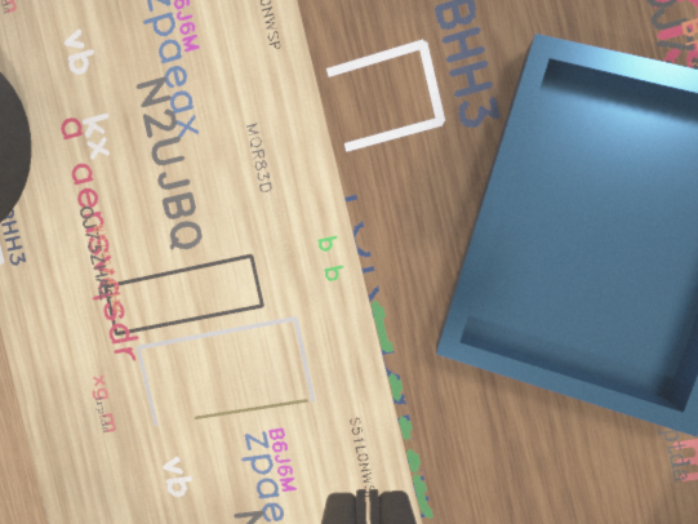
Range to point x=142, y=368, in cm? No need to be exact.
24 cm
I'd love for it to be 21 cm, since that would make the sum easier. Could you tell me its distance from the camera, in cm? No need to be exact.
24 cm
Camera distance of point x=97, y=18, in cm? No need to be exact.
23 cm
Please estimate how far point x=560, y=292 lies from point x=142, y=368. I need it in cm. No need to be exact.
19 cm
